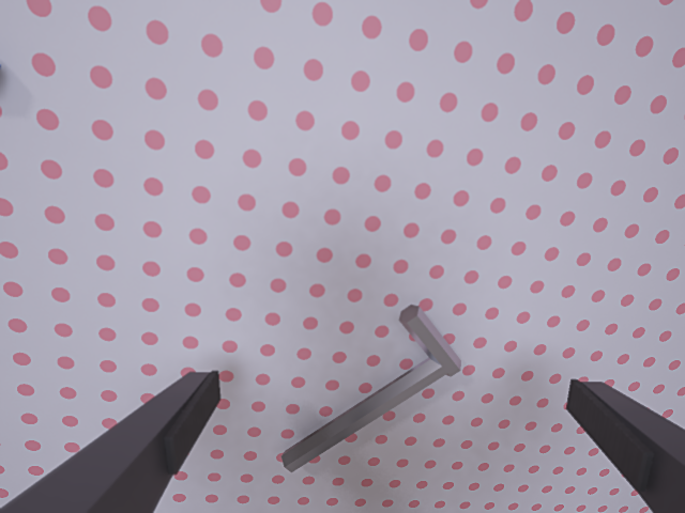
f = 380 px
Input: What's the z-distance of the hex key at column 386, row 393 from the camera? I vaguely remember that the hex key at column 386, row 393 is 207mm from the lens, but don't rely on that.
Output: 138mm
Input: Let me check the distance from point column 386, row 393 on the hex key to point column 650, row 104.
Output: 125mm
